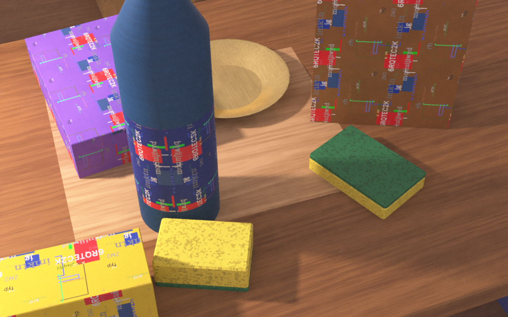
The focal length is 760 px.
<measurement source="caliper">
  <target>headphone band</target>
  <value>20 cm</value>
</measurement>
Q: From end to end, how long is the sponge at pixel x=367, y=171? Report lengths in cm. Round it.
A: 11 cm.
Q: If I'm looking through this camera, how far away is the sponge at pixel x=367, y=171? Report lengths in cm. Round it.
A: 84 cm.
